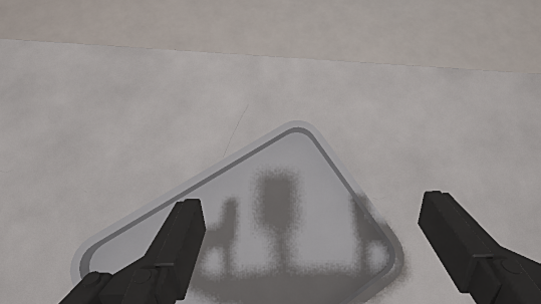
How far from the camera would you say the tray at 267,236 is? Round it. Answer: 0.24 m
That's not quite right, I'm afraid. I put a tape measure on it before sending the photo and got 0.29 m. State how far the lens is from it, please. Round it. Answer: 0.29 m
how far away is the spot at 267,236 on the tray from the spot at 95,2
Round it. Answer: 1.6 m
